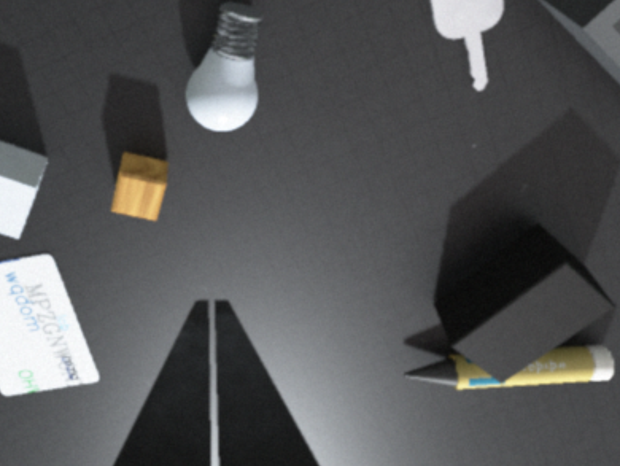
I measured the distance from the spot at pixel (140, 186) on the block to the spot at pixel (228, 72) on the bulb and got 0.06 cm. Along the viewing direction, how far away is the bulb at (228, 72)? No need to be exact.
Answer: 0.27 m from the camera.
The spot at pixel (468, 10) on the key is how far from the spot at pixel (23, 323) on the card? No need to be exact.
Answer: They're about 0.26 m apart.
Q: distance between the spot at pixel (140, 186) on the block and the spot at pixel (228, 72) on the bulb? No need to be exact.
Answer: It looks closer to 0.06 m, so I'd double-check that 0.06 cm.
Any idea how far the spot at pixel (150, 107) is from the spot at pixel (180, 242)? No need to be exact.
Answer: That's roughly 0.07 m.
